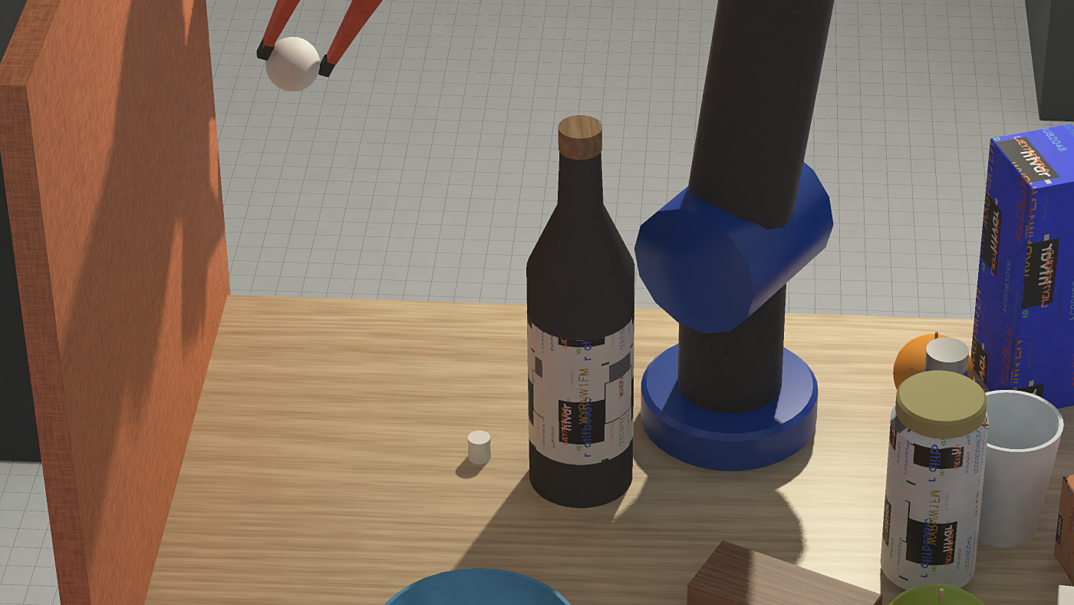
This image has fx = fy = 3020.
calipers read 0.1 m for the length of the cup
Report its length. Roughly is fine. 0.1 m
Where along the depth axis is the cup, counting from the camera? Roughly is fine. 1.9 m
